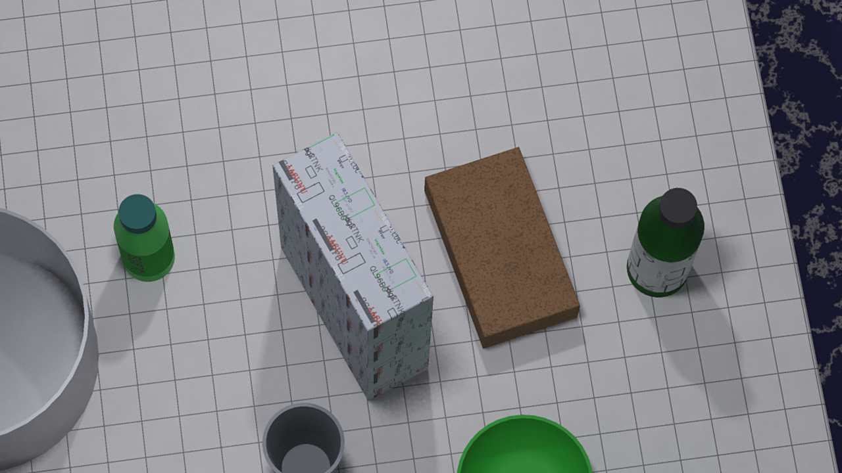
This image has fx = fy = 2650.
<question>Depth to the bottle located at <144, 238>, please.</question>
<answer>2.17 m</answer>
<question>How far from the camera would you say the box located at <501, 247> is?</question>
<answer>2.23 m</answer>
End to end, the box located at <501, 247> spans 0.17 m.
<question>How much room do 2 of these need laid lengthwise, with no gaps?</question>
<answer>0.34 m</answer>
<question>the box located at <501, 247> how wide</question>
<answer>0.1 m</answer>
